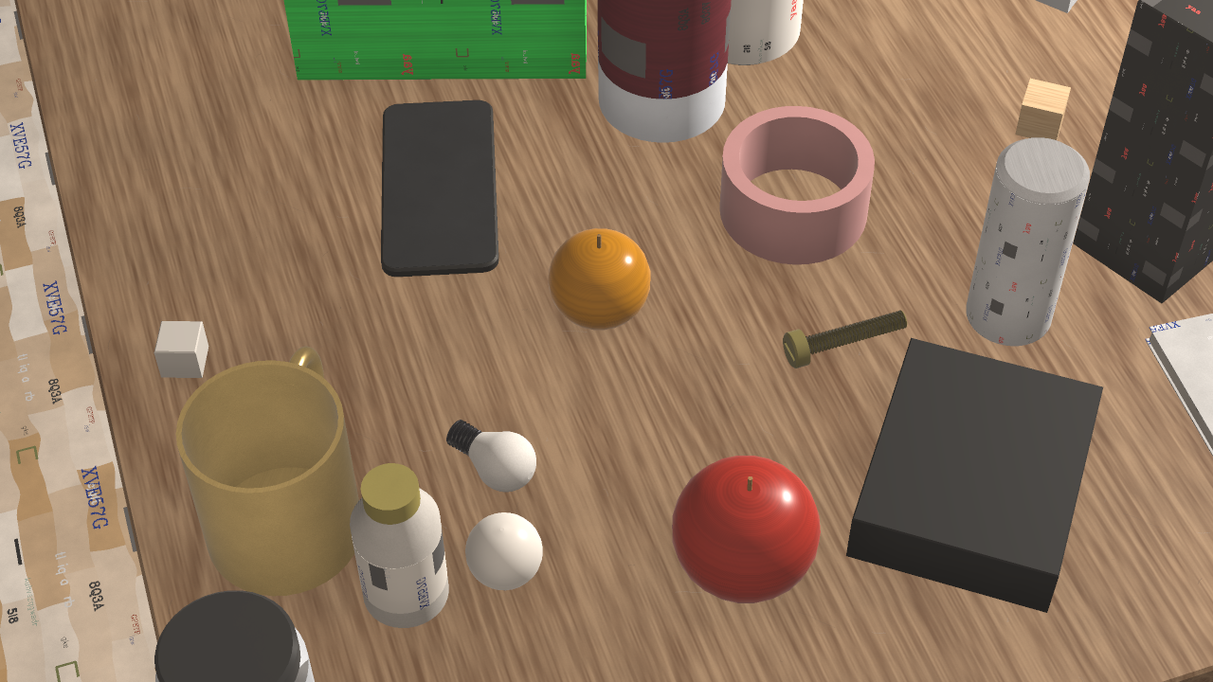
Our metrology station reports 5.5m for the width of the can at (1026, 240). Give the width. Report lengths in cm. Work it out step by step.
5.5m can't be right, so I'll go by the picture.
Depth ≈ 112.3 cm
Opposite edges: (982, 230), (1069, 253)
Span in pixels = √((1069 - 982)² + (253 - 230)²) = 90 px
Focal length ≈ 1920 px
Physical span = depth × span in pixels / focal length = 112.3 × 90 / 1920 = 5.3 cm
